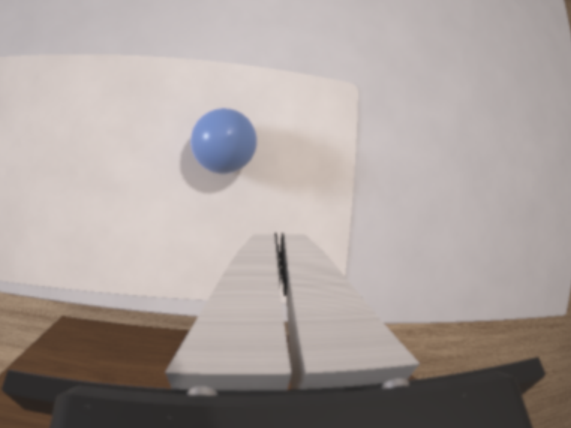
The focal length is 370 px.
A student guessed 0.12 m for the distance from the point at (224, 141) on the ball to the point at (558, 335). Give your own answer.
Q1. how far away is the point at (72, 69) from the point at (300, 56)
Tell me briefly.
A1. About 0.265 m apart.

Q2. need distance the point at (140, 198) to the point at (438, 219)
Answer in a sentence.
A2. My estimate is 0.372 m.

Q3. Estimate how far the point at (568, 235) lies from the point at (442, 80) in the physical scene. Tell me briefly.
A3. approx 0.386 m

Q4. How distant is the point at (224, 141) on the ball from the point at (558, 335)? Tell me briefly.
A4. Around 2.391 m, point to point.

